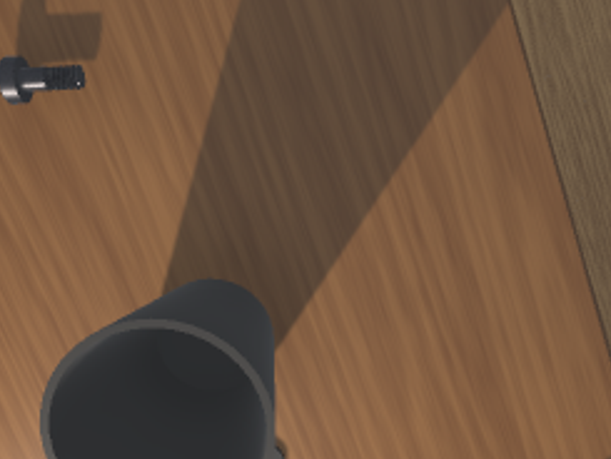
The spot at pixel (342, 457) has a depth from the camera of 376mm.
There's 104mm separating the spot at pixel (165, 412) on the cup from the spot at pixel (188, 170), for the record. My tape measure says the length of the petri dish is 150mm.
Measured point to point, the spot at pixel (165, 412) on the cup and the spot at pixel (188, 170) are 104mm apart.
